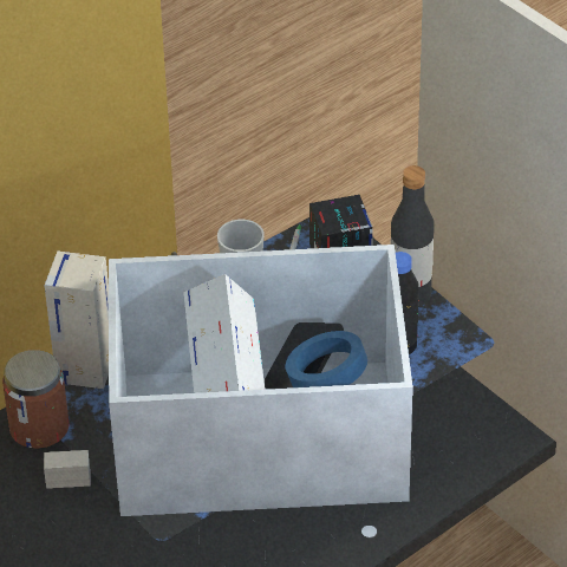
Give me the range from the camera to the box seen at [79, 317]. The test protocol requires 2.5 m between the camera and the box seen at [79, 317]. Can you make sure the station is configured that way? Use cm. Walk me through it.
True size ≈ 8.1 cm
Edges: (49, 319), (108, 319)
Apparent size = 108 - 49 = 59 px
Focal length ≈ 2320 px
Distance = focal length · true size / apparent size = 2320 · 8.1 / 59 = 318.5 cm
